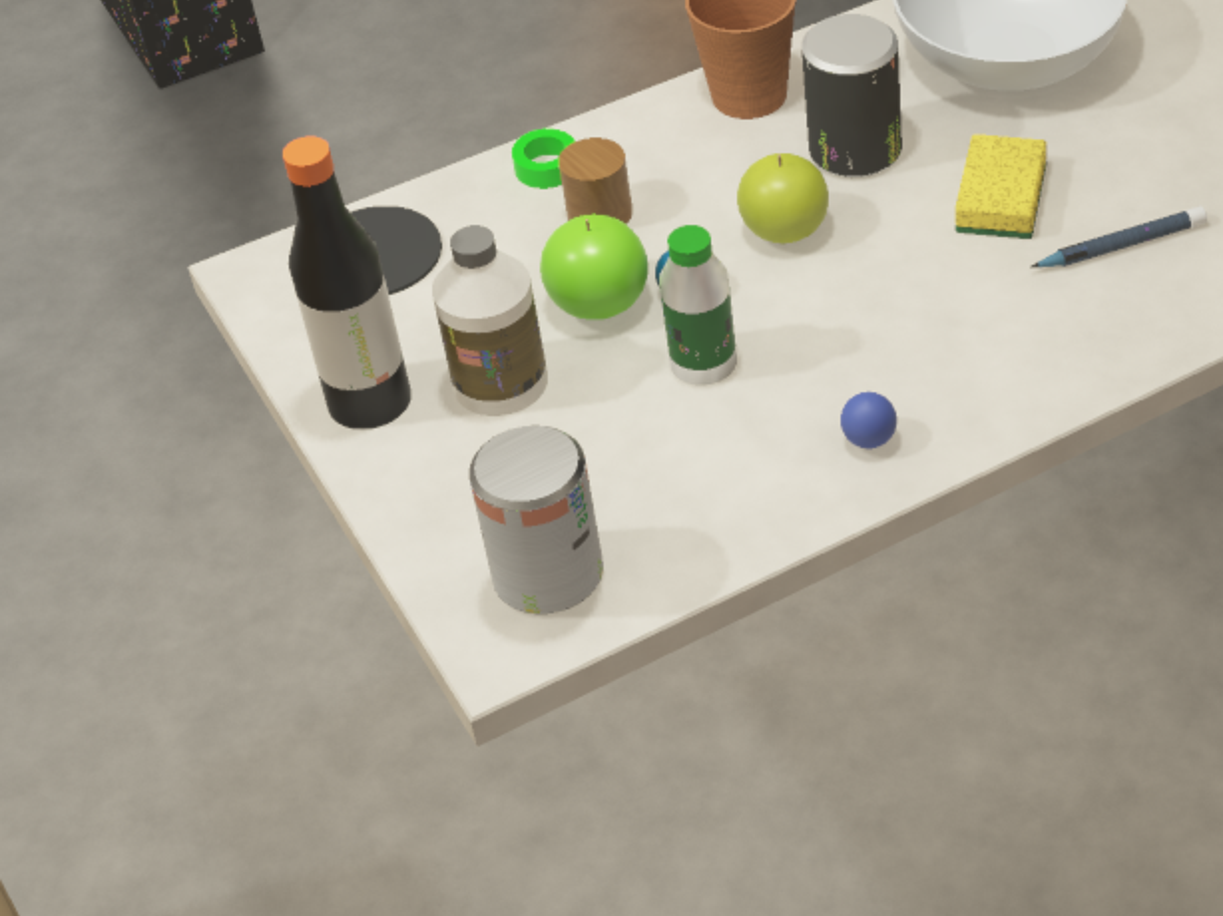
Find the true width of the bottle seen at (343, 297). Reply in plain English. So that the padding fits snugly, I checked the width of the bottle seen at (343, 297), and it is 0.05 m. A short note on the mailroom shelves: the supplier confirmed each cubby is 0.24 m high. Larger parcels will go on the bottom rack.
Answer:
0.05 m, going by the figure you gave.
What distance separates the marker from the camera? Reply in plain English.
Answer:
It's 1.61 m away.
